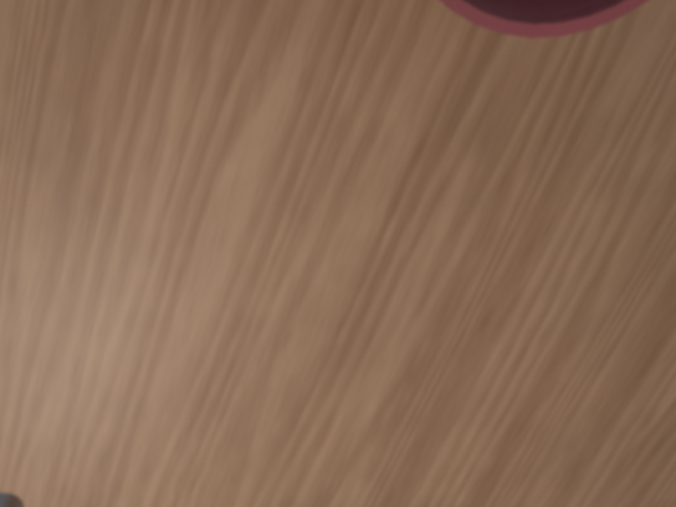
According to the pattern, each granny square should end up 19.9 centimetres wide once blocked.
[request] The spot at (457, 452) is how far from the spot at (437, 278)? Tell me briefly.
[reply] Looks like 9 centimetres.
